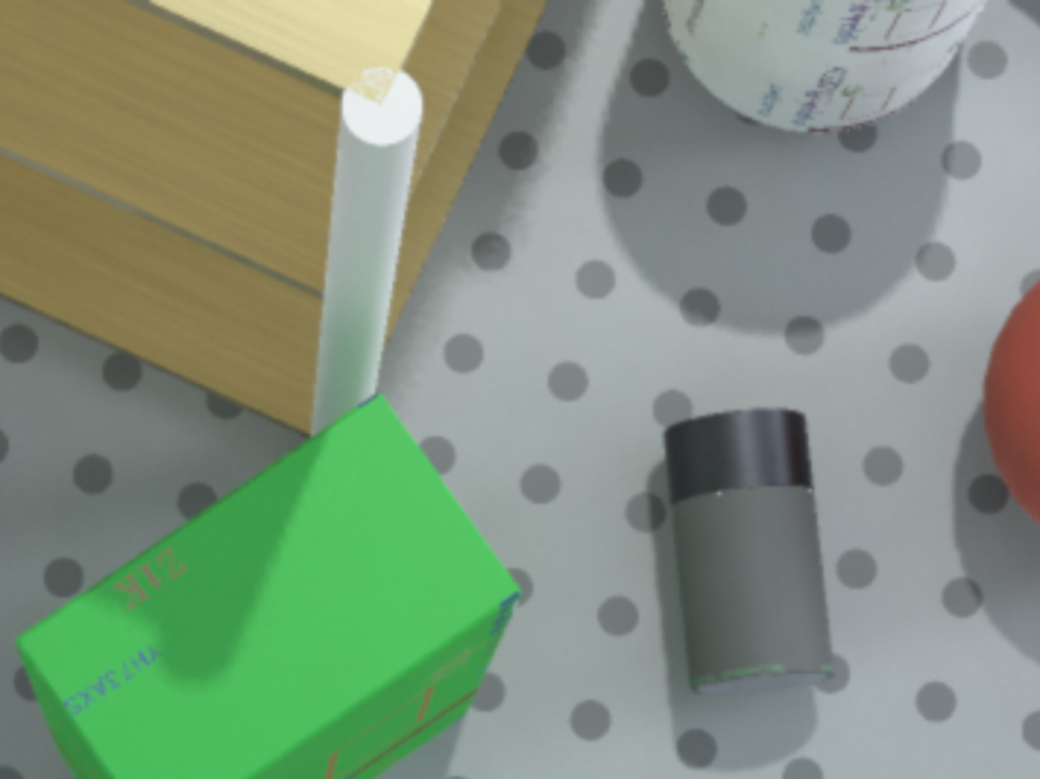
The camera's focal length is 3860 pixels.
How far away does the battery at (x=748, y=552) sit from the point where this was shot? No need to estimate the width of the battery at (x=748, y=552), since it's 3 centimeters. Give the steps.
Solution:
Physical size ≈ 3.0 cm, as given
Edges: (678, 559), (818, 543)
Size in the image = sqrt((818 - 678)^2 + (559 - 543)^2) = 141 px
Depth = focal length * physical size / size in the image = 3860 * 3.0 / 141 = 82.1 cm
